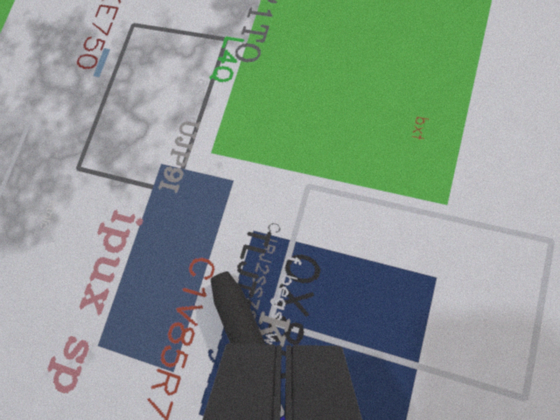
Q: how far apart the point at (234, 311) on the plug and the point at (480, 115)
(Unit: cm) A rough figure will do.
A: 10 cm
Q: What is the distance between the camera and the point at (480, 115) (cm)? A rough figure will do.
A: 14 cm
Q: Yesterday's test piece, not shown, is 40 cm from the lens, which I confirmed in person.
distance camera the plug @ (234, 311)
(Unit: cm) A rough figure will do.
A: 13 cm
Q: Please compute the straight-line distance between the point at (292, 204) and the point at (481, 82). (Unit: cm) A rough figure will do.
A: 7 cm
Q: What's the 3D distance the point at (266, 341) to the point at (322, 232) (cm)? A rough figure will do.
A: 4 cm
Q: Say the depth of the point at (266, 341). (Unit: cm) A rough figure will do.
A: 14 cm
